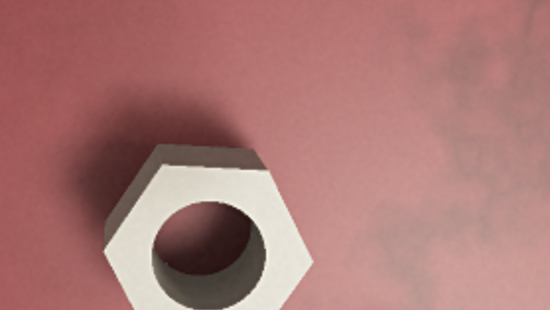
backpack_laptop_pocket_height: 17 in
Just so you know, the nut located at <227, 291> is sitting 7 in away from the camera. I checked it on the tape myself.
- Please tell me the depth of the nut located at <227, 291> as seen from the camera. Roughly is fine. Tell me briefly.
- 7 in from the camera.
